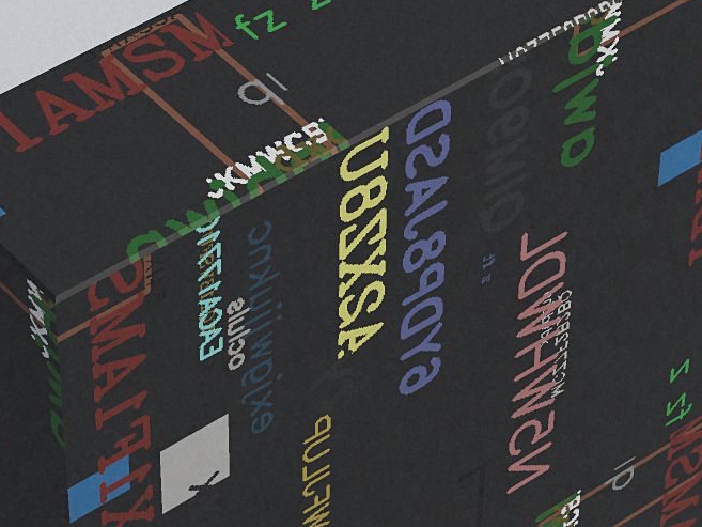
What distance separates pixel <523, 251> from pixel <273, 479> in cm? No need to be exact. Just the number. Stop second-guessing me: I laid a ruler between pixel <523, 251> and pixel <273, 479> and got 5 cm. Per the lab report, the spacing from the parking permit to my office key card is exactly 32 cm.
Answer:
5
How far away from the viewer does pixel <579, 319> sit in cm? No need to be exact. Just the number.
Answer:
54
